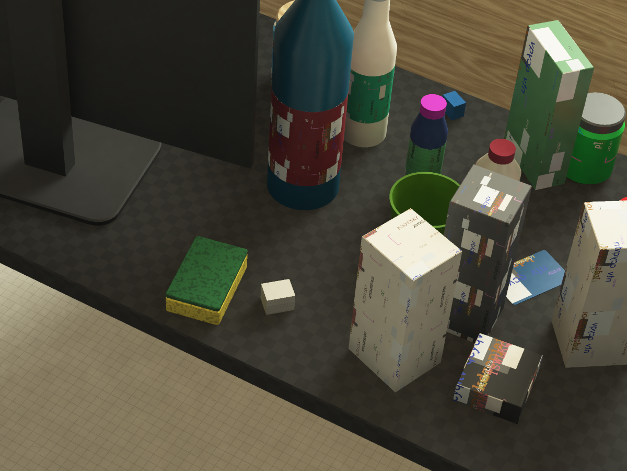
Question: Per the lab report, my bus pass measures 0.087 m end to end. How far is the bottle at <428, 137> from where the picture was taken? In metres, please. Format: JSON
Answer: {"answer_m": 1.67}

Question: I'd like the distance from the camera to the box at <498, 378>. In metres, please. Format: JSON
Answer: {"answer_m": 1.51}

